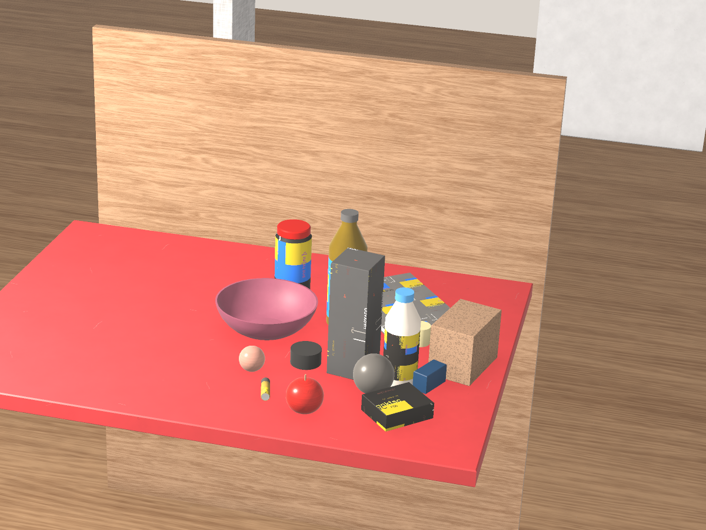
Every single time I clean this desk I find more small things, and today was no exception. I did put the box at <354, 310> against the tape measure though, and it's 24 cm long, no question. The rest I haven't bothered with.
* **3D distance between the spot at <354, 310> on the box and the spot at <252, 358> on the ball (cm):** 21
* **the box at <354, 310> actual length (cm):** 24
